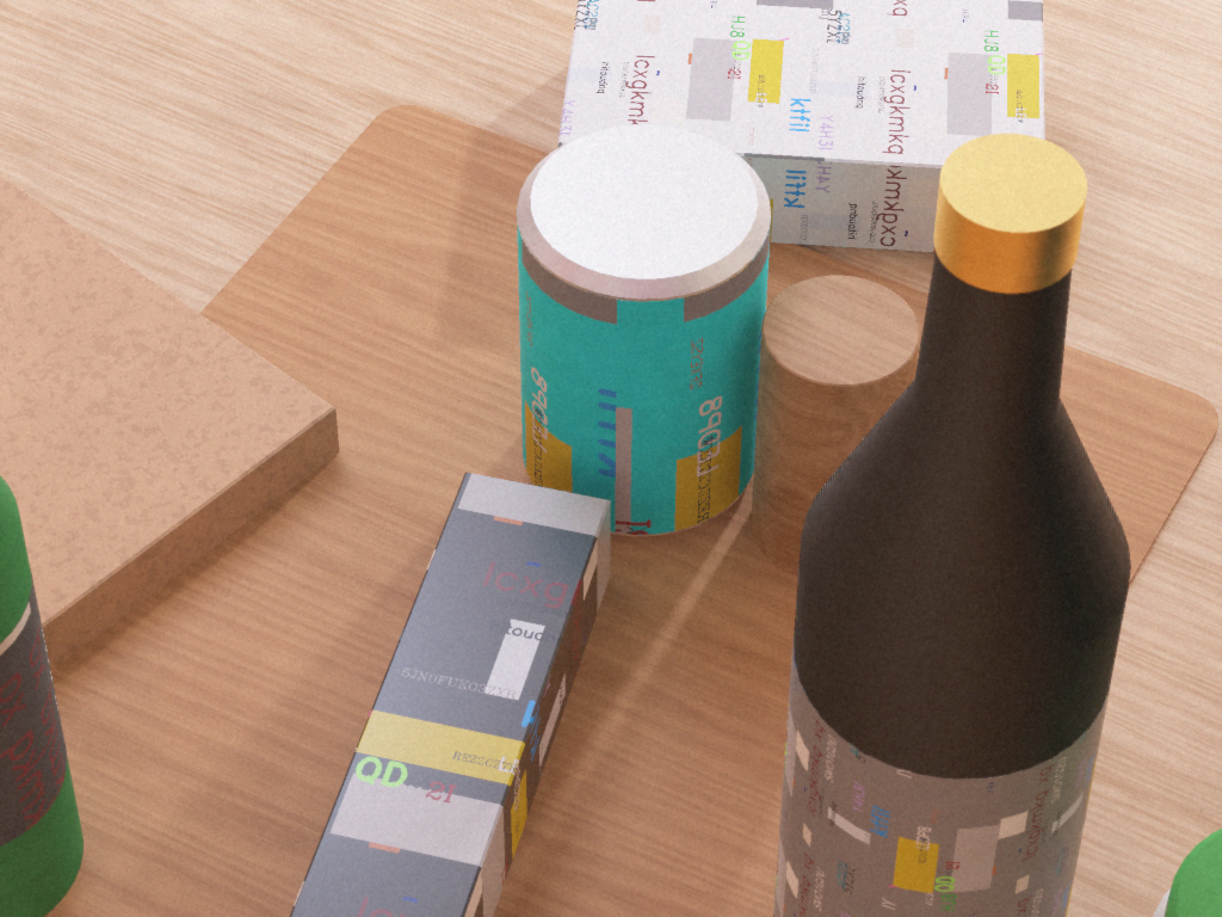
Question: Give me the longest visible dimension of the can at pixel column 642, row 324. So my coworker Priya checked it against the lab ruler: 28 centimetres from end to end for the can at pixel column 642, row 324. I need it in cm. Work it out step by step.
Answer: Actual size = 28.0 cm (your figure)
There's nothing to calculate: the length is 28.0 cm.
